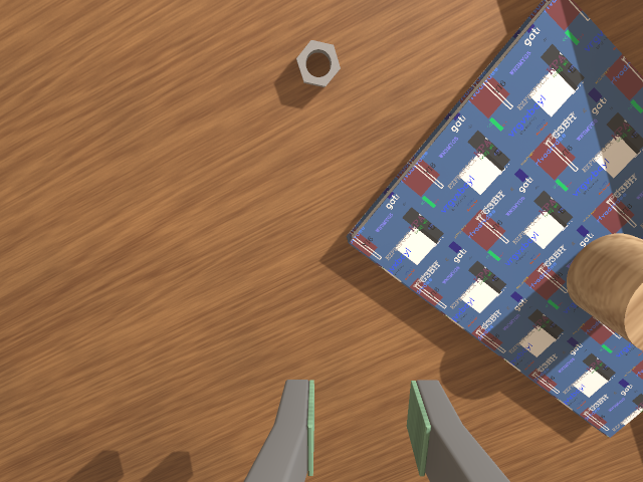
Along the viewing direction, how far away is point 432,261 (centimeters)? 22.4
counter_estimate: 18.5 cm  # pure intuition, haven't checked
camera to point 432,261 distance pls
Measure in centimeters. 22.4
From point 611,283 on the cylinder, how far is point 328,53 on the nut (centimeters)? 18.3
